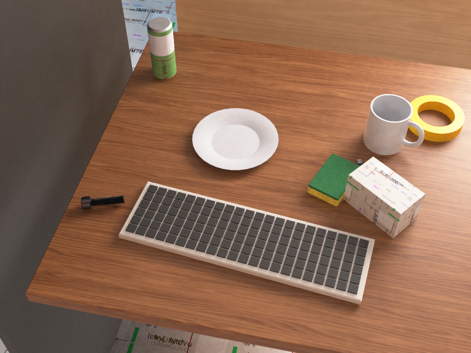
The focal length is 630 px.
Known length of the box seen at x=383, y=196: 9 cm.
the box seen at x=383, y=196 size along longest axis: 9 cm
